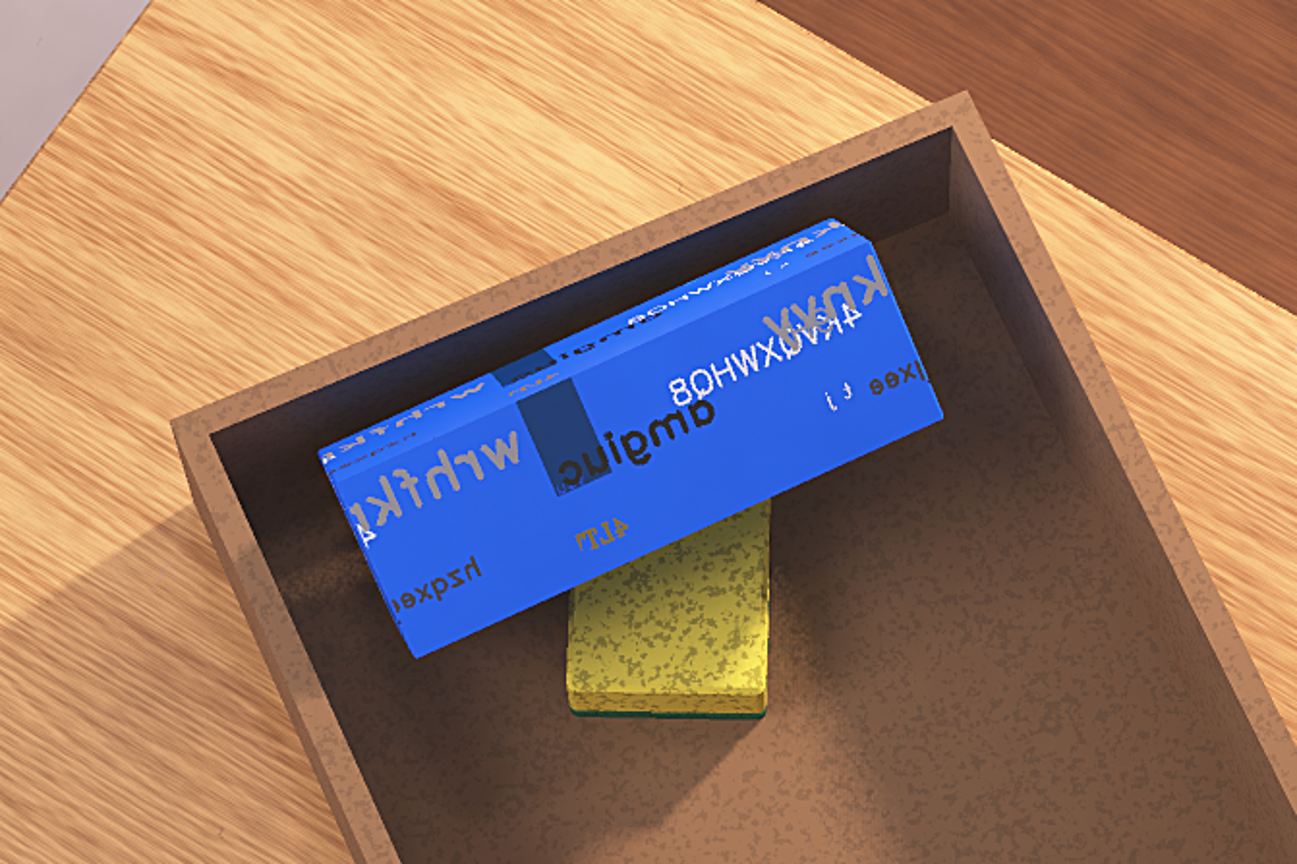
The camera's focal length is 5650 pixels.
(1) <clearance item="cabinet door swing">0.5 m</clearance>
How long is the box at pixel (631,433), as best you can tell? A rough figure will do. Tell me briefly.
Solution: I'd say 0.2 m.
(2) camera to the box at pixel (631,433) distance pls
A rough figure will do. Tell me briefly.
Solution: It's about 1.9 m away.
